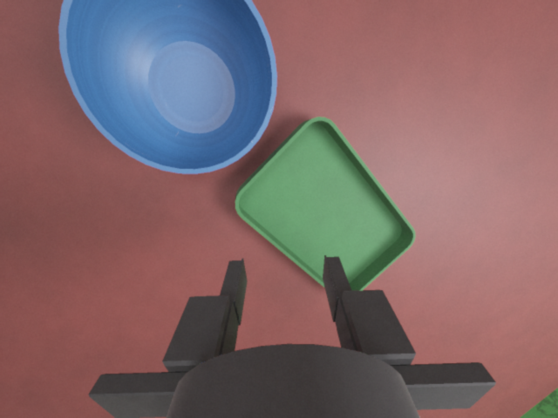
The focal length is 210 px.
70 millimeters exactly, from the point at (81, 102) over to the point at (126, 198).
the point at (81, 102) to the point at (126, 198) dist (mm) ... 70
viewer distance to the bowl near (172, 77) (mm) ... 132
